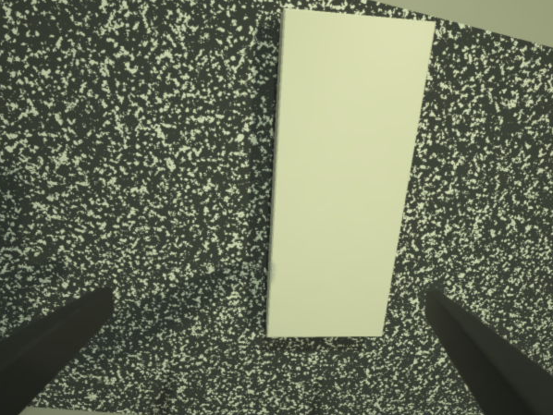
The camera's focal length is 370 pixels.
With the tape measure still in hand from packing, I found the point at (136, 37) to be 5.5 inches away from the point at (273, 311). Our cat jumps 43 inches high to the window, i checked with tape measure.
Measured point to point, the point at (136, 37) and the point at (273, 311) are 5.5 inches apart.
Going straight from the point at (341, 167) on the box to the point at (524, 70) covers 4.1 inches.
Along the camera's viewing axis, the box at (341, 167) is 6.3 inches out.
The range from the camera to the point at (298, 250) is 6.8 inches.
